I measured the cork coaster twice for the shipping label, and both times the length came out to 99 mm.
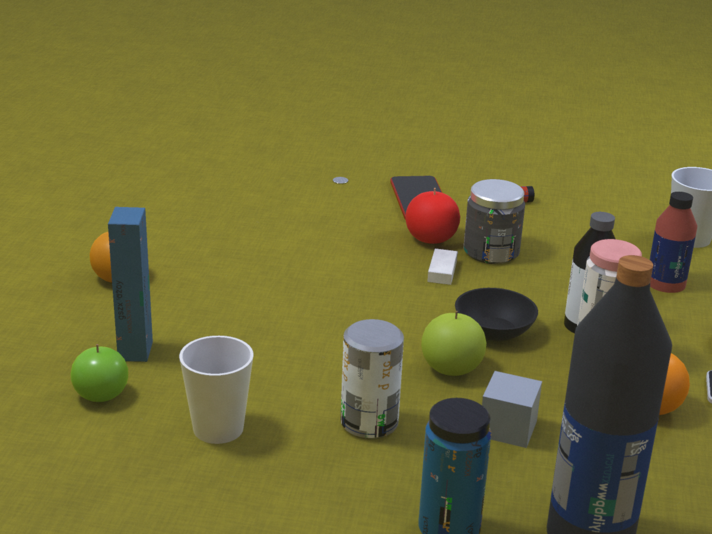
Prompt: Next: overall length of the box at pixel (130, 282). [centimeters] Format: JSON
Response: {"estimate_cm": 19.3}

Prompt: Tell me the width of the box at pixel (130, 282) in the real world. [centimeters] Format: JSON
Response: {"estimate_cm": 4.4}

